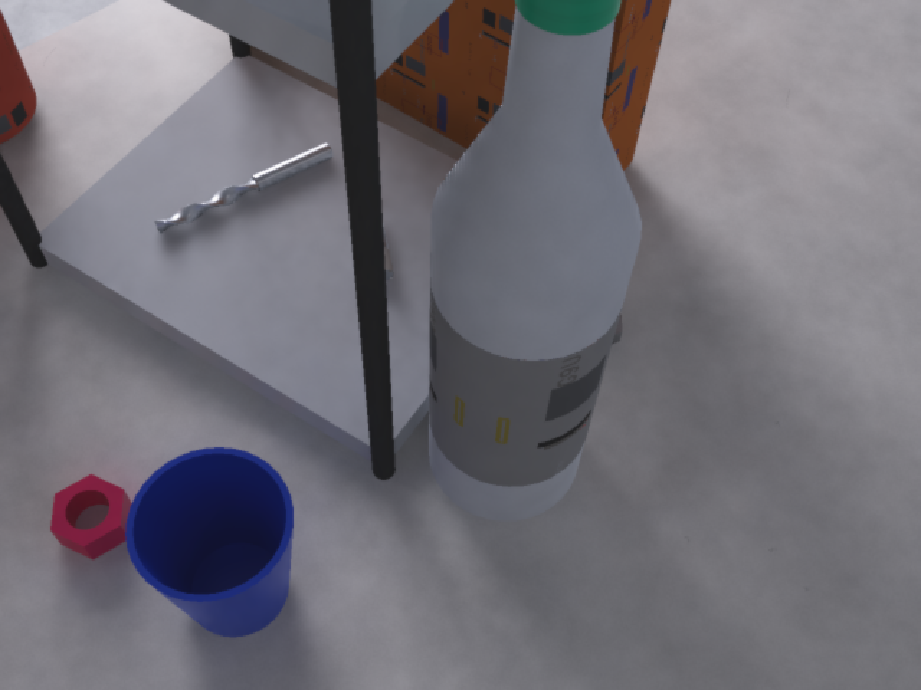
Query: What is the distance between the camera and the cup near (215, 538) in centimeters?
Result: 49.9 cm.
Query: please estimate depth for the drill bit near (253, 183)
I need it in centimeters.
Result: 60.1 cm.
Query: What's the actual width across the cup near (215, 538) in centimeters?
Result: 6.7 cm.
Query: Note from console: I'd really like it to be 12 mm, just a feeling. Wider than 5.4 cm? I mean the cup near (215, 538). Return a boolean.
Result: True
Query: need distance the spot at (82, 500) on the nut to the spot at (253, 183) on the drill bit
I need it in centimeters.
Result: 19.9 cm.
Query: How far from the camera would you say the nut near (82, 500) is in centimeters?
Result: 51.2 cm.
